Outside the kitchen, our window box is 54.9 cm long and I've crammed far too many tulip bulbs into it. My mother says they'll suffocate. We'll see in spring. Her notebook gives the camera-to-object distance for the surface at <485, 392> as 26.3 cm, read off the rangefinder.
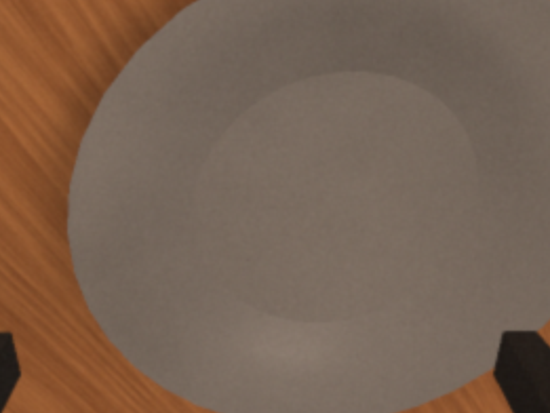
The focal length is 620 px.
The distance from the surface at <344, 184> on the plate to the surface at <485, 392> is 12.8 cm.
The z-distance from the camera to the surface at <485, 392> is 26.3 cm.
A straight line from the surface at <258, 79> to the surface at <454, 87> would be 5.7 cm long.
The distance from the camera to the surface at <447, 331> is 22.5 cm.
